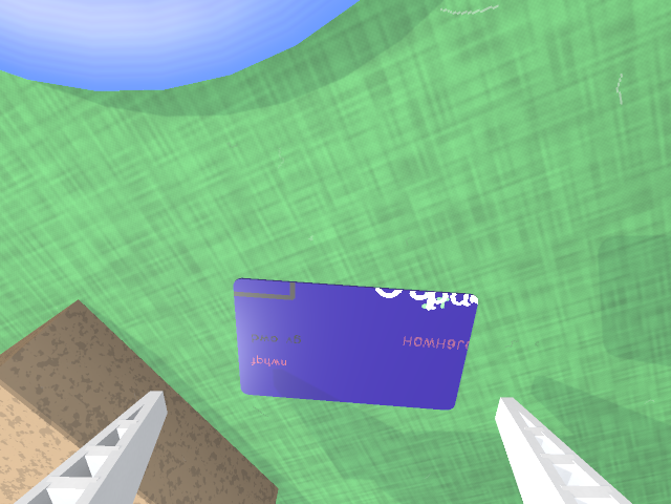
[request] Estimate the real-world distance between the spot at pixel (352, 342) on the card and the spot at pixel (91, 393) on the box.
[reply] 91 millimetres
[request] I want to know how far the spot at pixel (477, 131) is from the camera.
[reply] 120 millimetres
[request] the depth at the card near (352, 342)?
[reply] 154 millimetres
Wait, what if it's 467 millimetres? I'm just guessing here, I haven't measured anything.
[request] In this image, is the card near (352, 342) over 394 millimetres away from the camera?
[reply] No
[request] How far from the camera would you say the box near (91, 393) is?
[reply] 139 millimetres
